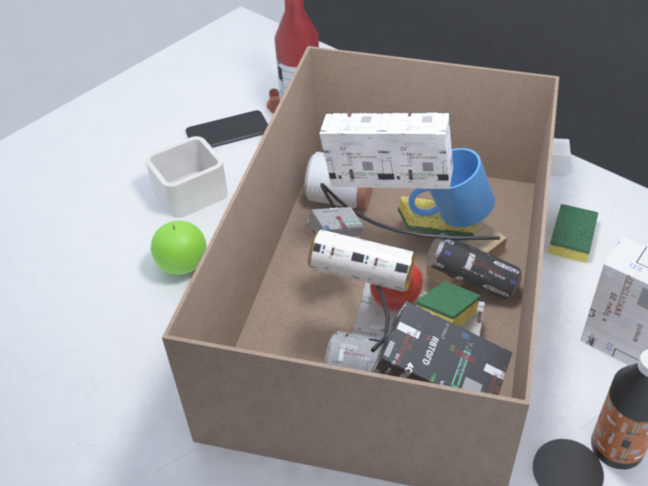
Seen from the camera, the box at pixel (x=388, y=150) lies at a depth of 43.3in.
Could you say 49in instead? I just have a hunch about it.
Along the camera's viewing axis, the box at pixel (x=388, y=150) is 43.3in out.
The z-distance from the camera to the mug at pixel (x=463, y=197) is 45in.
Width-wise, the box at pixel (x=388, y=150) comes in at 4.2in.
